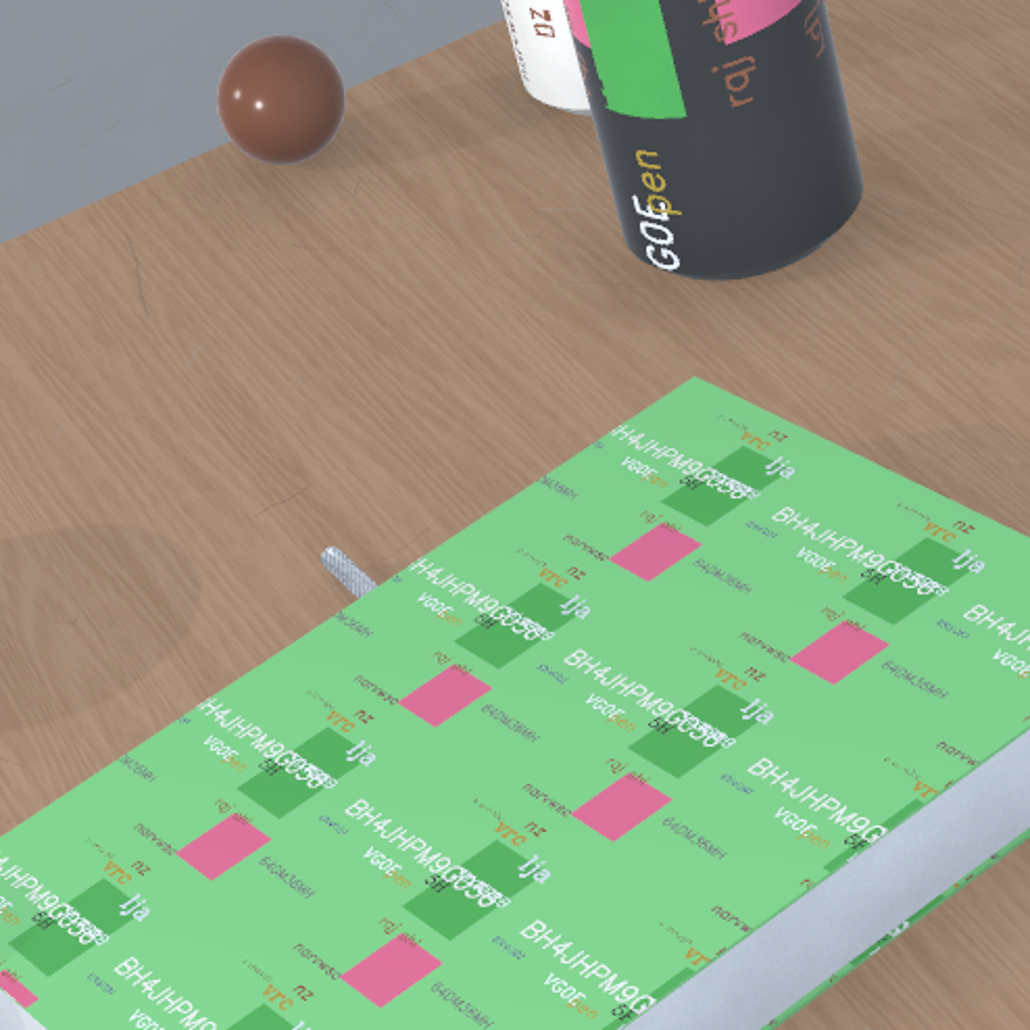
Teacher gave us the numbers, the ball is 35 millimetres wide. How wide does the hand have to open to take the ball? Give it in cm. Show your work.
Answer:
Real span ≈ 3.5 cm, as given
No estimate is needed, so the answer is 3.5 cm.
